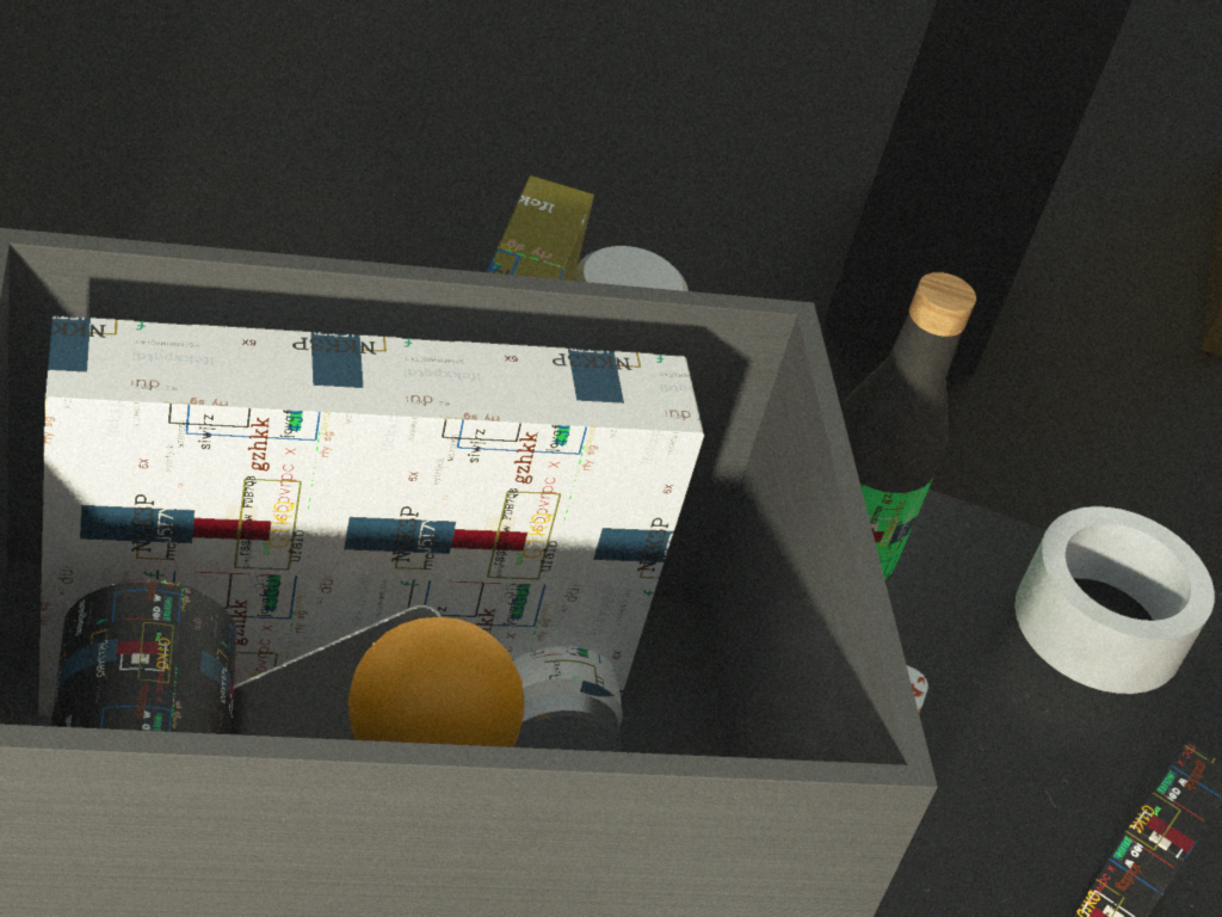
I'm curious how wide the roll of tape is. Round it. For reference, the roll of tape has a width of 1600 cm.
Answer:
It looks closer to 10 cm, so I'd double-check that 1600 cm.
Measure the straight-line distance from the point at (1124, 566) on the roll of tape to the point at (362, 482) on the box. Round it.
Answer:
Around 53 cm.
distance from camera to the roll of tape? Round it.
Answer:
Around 128 cm.
